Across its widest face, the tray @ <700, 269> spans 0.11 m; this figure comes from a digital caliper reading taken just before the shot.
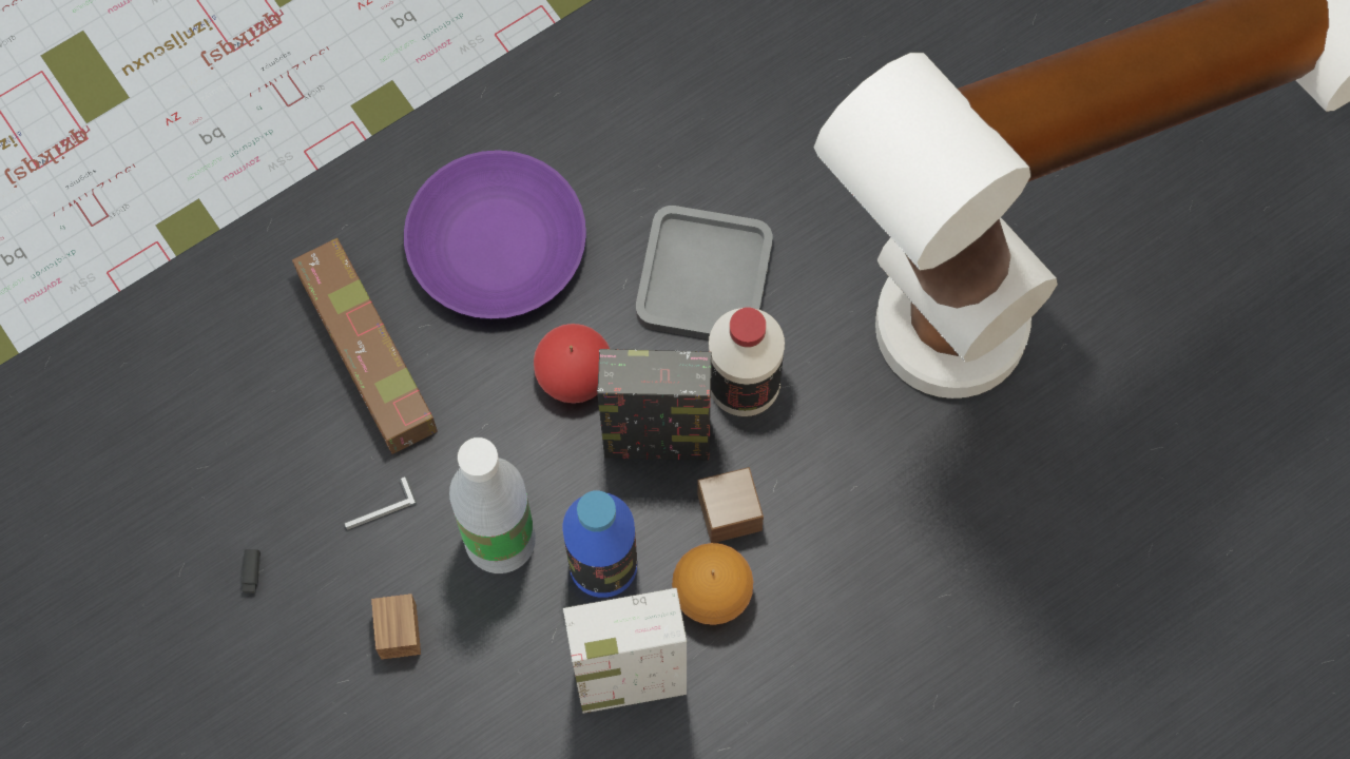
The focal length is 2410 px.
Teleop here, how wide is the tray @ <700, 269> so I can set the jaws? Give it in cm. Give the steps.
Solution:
Actual size = 11.0 cm (your figure)
Answer: 11.0 cm
